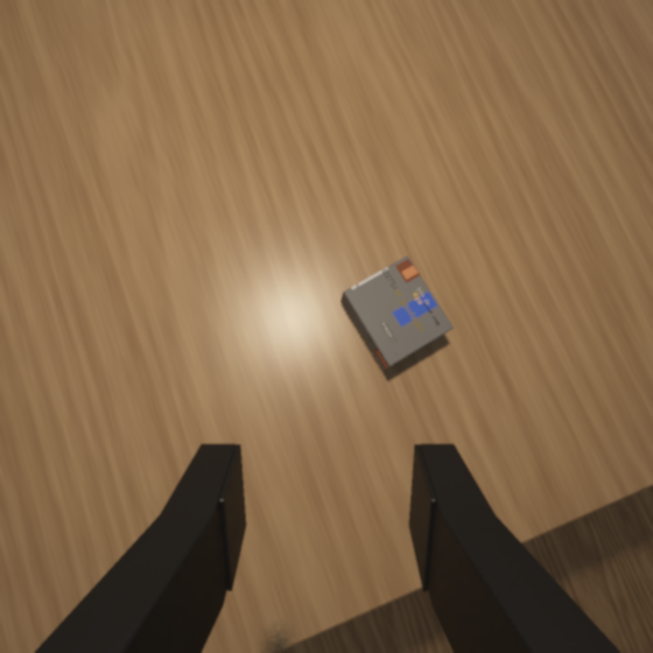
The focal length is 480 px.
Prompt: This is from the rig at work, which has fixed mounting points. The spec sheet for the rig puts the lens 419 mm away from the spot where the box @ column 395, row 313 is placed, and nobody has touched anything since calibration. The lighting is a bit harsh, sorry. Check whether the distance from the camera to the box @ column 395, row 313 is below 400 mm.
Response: no

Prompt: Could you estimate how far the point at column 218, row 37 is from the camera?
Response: approx. 506 mm

